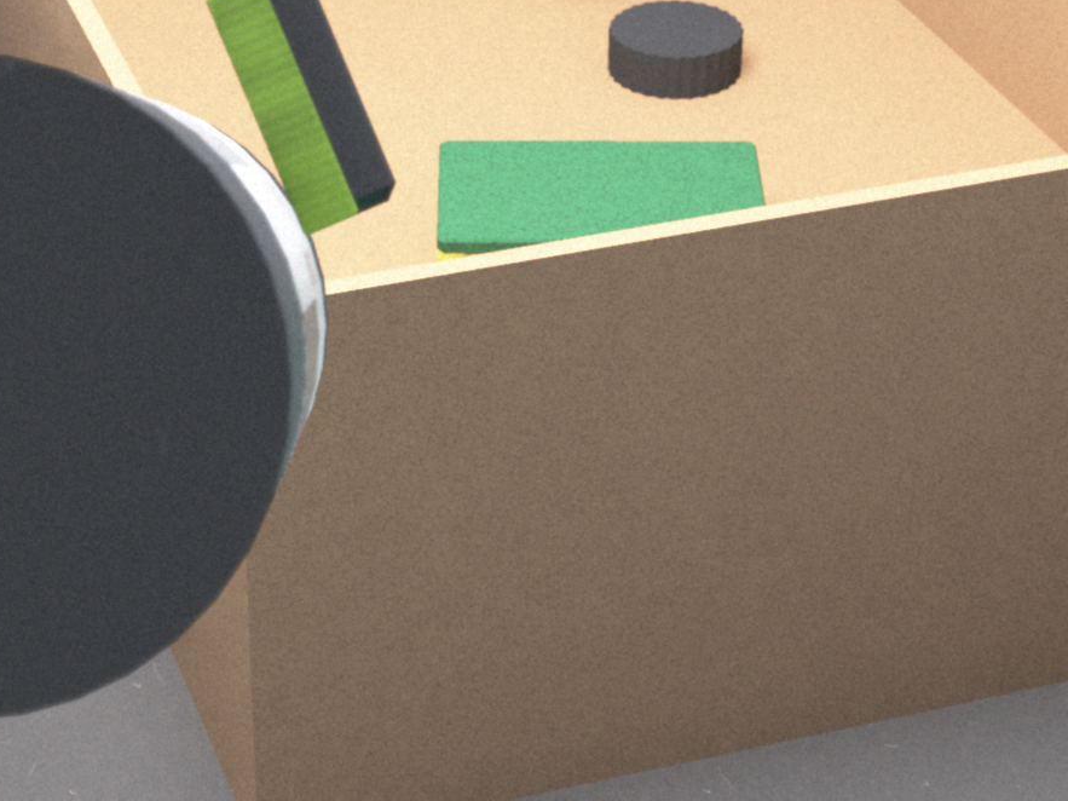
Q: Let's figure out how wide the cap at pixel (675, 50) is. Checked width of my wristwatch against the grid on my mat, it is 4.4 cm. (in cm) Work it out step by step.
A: Depth ≈ 118.4 cm
Opposite edges: (609, 47), (742, 52)
Span in the image = √((742 - 609)² + (52 - 47)²) = 133 px
Focal length ≈ 3030 px
Actual span = depth · span in the image / focal length = 118.4 · 133 / 3030 = 5.2 cm
